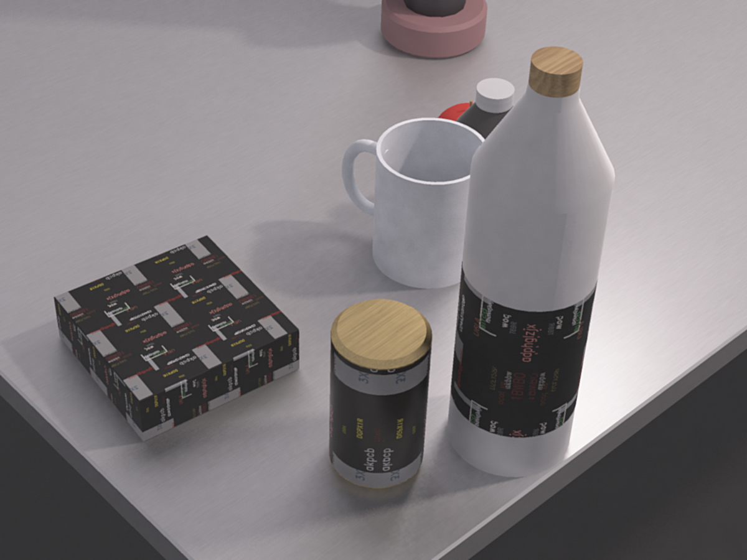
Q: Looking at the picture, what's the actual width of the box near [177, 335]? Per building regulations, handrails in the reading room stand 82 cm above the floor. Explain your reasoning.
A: Distance from the camera ≈ 107.6 cm
Endpoints: (89, 373), (262, 292)
Apparent span = √((262 − 89)² + (373 − 292)²) = 191 px
Focal length ≈ 1460 px
True span = distance from the camera × apparent span ÷ focal length = 107.6 × 191 ÷ 1460 = 14.1 cm
